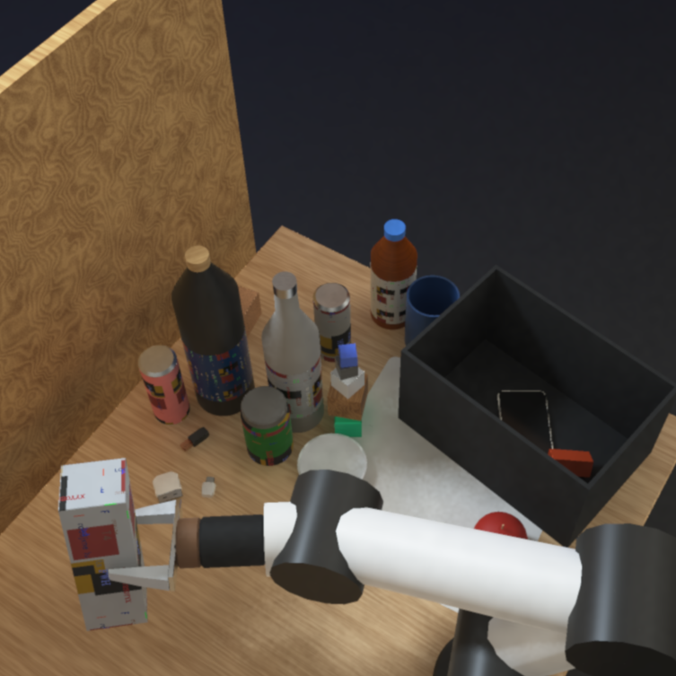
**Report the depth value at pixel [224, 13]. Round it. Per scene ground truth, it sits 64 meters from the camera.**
Roughly 3.2 meters. The 64 meters figure must have the wrong number or unit.

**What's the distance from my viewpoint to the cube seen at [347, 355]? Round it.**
Approx. 1.3 meters.

